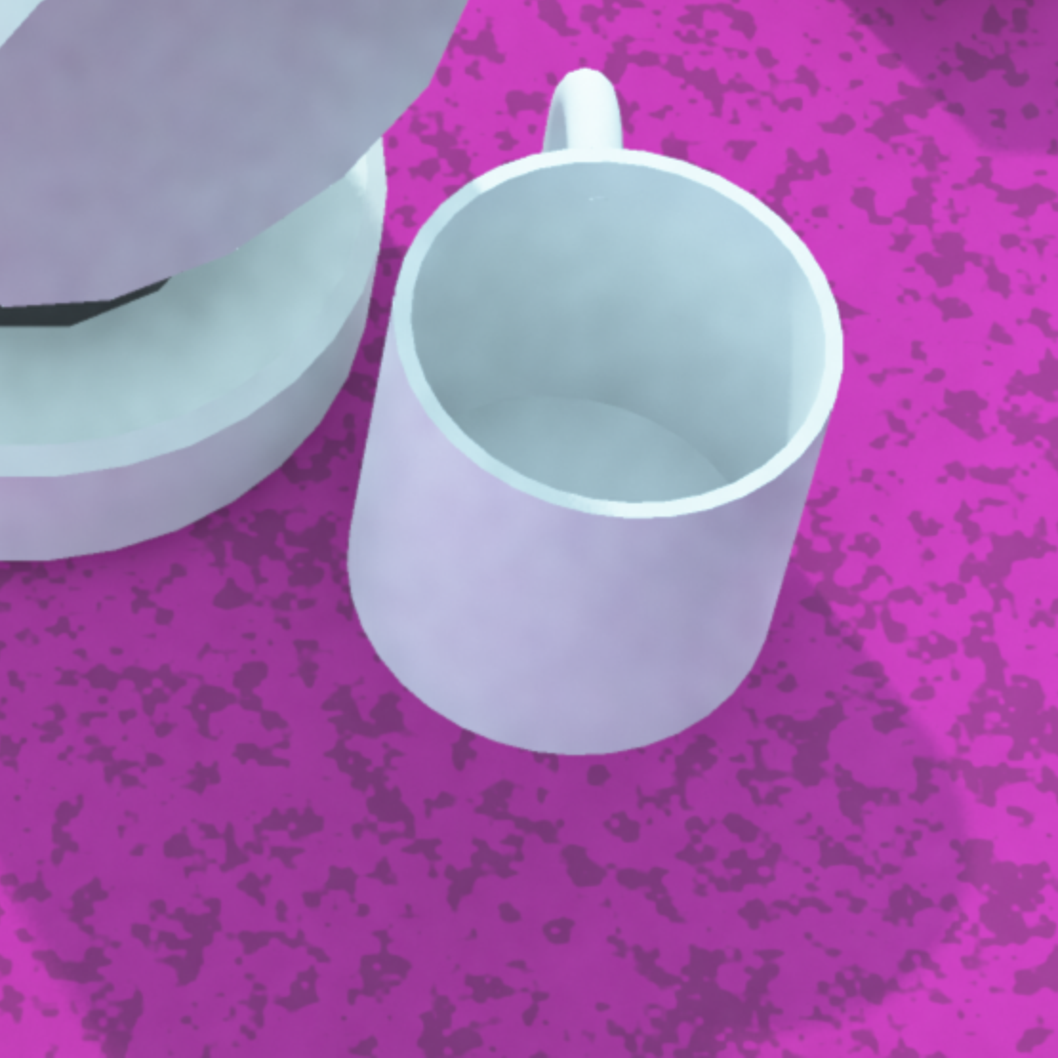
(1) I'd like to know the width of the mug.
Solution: 8 cm
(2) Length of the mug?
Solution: 11 cm
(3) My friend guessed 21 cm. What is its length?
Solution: 11 cm
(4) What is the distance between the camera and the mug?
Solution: 117 cm
